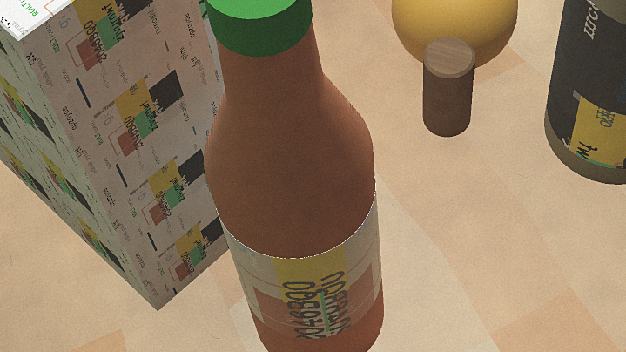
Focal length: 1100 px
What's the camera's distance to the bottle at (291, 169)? Around 36 cm.
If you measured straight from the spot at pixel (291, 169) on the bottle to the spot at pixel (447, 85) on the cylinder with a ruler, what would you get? Approximately 17.3 cm.
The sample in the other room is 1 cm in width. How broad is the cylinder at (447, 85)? Probably around 2.3 cm.
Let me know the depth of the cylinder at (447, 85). 51.7 cm or so.
